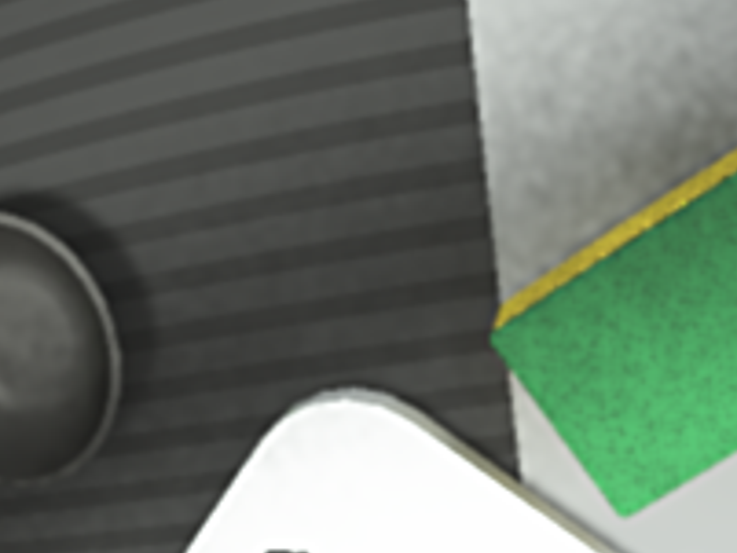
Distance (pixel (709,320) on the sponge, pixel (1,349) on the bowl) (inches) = 10
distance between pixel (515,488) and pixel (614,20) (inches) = 6.3
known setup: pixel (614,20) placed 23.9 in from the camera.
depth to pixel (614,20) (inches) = 23.9
